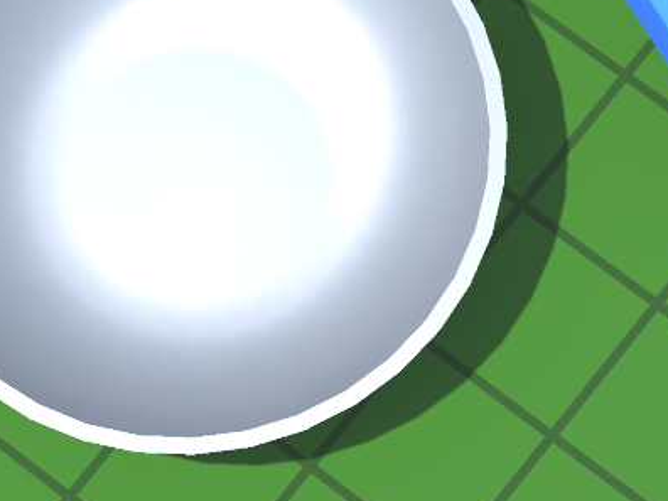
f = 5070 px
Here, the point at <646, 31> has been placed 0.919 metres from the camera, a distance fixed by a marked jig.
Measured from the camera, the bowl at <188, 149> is 0.916 metres away.
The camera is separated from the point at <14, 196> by 0.914 metres.
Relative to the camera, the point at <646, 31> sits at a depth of 0.919 metres.
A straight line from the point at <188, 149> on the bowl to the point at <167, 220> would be 0.014 metres long.
